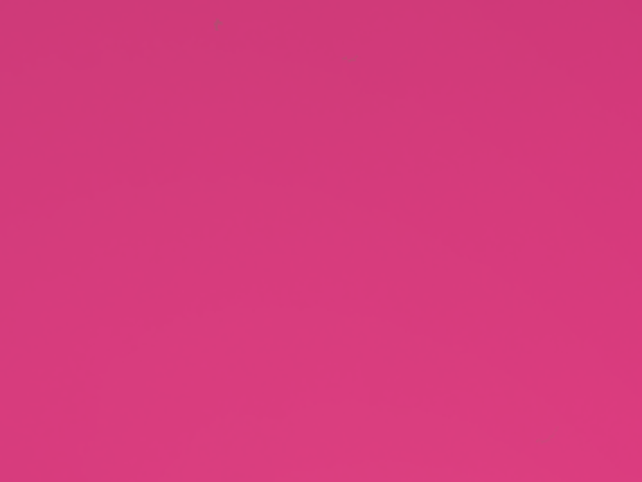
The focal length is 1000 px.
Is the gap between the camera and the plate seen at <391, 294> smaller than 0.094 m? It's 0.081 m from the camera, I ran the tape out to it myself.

Yep

